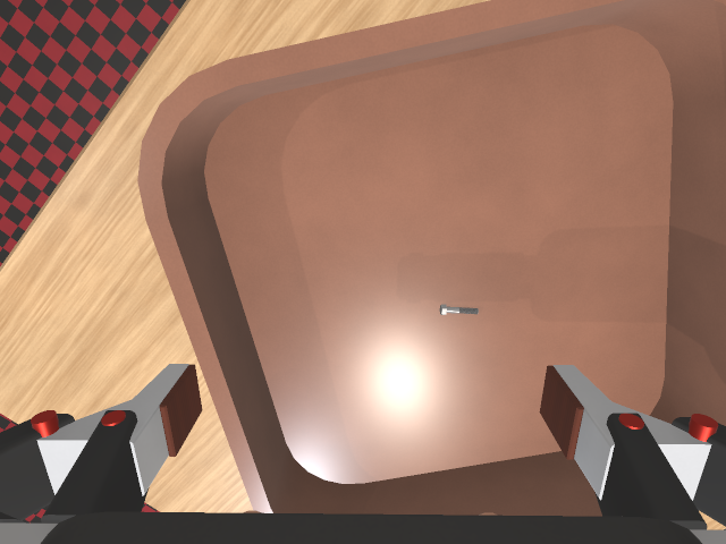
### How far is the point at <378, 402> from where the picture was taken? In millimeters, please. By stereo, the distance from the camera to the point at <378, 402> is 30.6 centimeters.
306

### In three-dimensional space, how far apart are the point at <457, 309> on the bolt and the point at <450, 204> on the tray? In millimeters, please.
68

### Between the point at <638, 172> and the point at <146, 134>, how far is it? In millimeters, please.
269

